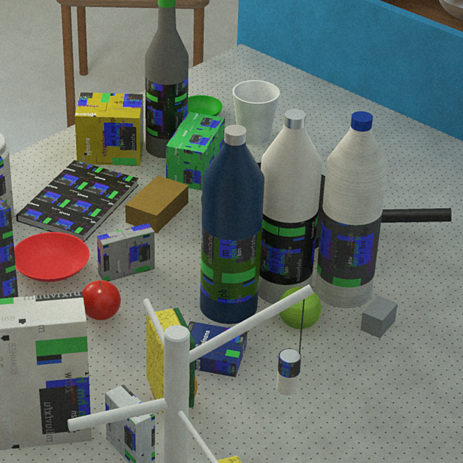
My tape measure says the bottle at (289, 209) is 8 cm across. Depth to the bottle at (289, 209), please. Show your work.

Physical size ≈ 8.0 cm (from the question)
Edge pixels: (263, 206), (318, 207)
Size in pixels = √((318 - 263)² + (207 - 206)²) = 55 px
Focal length ≈ 1250 px
Depth = focal length · physical size / size in pixels = 1250 · 8.0 / 55 = 181.8 cm
